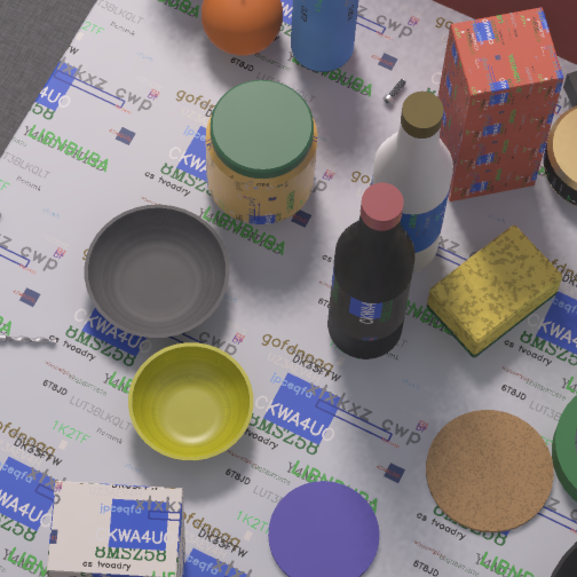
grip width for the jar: 0.09 metres.
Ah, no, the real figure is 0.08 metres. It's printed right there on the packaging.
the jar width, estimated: 0.08 metres.
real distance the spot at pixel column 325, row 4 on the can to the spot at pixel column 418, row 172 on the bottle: 0.18 metres.
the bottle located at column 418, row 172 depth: 1.72 metres.
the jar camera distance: 1.8 metres.
